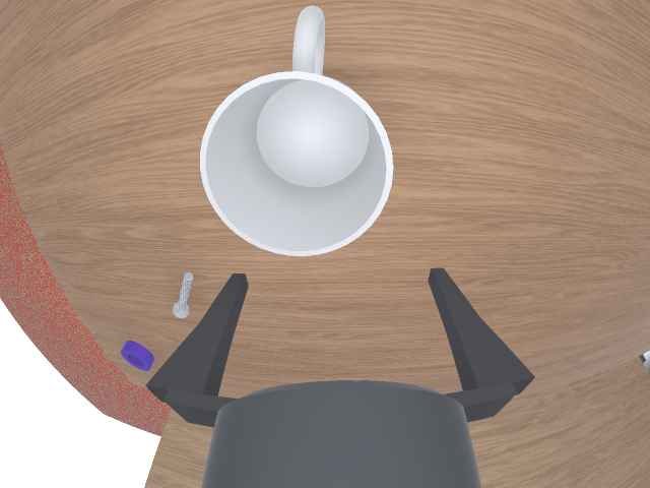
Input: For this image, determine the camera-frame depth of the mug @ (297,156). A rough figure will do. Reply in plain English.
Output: The camera sees the mug @ (297,156) at a depth of 20cm.
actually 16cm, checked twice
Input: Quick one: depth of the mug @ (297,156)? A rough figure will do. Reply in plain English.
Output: In camera coordinates, the mug @ (297,156) has a depth of 16cm.
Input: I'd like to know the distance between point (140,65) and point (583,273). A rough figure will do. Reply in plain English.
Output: Point (140,65) and point (583,273) are 41cm apart.
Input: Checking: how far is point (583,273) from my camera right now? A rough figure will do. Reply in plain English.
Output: Point (583,273) has a depth from the camera of 20cm.
